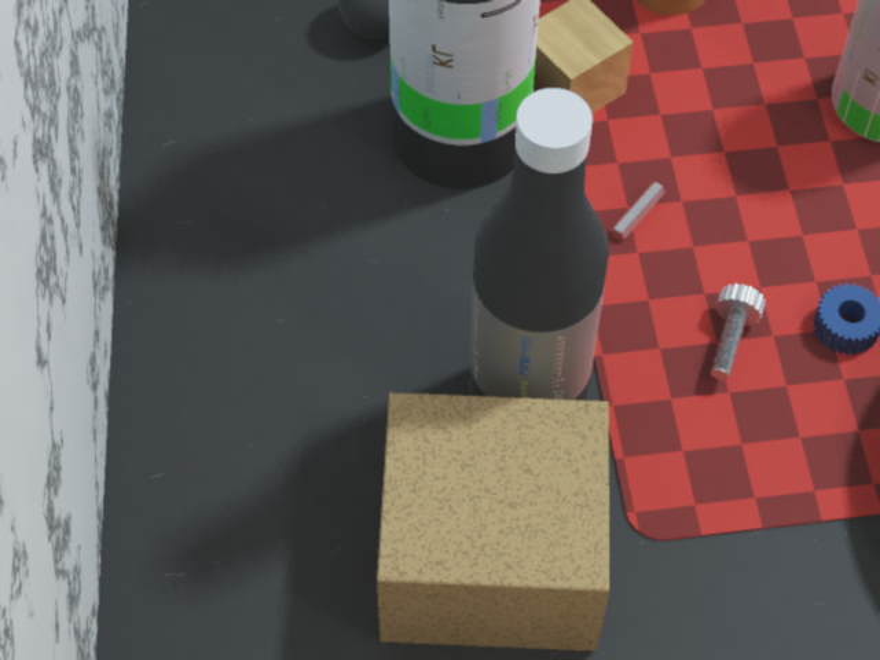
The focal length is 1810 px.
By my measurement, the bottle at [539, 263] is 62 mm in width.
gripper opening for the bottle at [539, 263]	62 mm.
